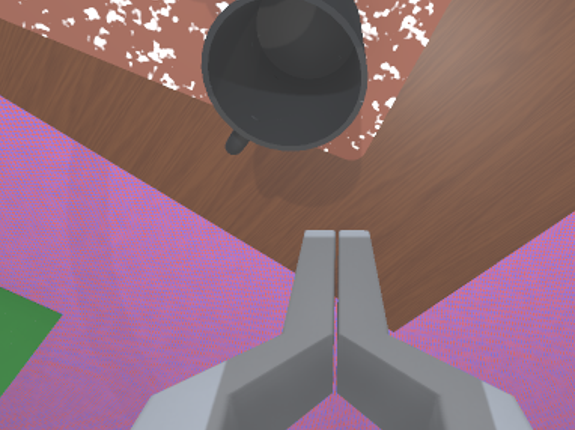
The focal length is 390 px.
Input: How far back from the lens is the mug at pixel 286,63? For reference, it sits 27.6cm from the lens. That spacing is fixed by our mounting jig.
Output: 27.6cm
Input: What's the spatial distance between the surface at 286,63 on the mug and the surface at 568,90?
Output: 21.8cm
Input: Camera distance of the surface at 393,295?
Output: 42cm
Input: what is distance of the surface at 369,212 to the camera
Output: 35.5cm
